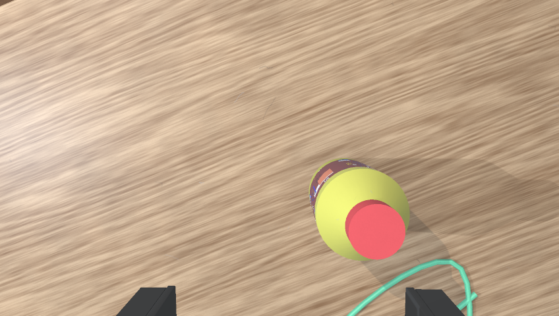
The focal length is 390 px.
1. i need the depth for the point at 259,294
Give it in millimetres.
Roughly 347mm.
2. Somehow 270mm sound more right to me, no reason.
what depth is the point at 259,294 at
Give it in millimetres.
Roughly 347mm from the viewpoint.
